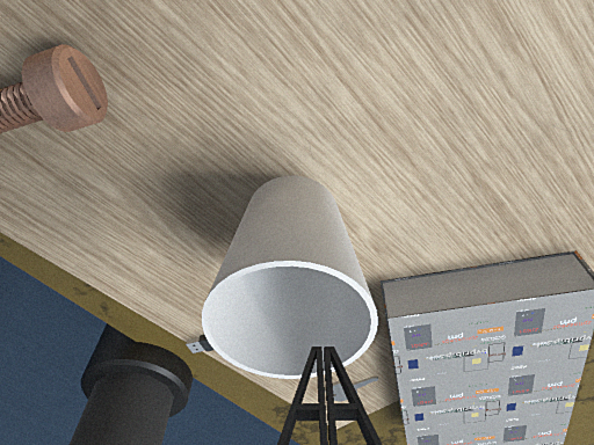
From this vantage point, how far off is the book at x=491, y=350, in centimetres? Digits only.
30.1
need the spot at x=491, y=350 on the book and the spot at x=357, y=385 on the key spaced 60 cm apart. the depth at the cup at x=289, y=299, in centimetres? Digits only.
26
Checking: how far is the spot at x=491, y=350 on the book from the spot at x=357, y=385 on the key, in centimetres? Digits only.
12.8
